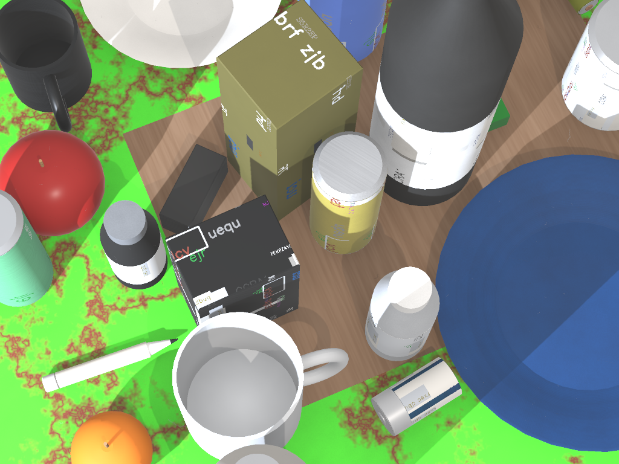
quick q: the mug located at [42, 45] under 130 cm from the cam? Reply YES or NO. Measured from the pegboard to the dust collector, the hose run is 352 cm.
YES
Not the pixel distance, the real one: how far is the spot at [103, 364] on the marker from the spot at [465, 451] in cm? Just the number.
28
